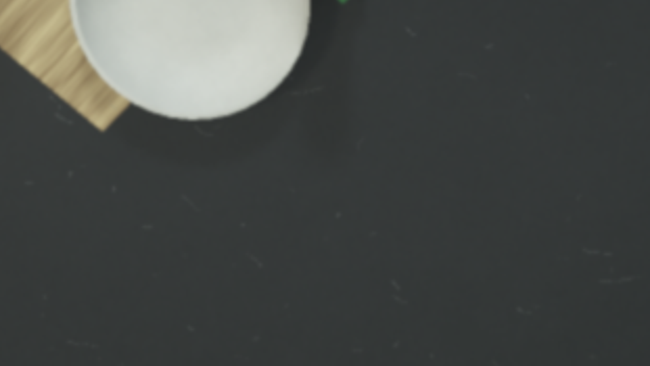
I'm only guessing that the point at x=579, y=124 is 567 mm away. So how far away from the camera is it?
Approx. 497 mm.
